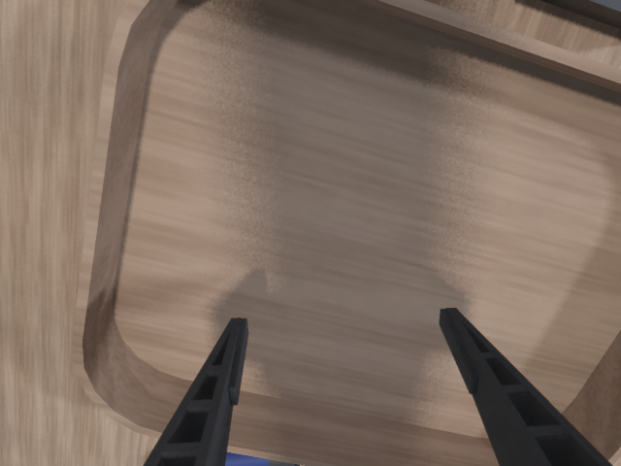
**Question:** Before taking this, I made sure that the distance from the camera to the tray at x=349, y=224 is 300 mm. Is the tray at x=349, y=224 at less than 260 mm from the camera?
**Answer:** No.

